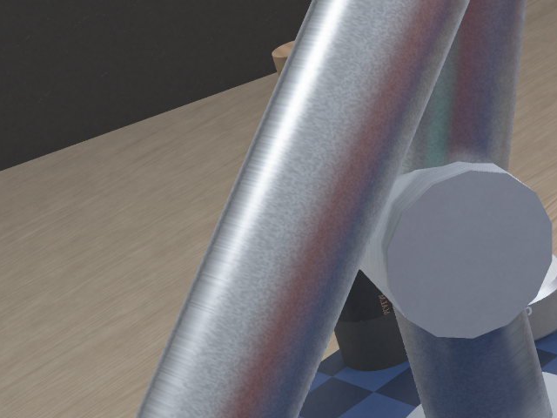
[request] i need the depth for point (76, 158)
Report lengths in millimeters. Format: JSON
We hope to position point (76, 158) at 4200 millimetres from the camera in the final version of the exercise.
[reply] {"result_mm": 4625}
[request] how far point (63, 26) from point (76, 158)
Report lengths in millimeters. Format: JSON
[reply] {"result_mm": 371}
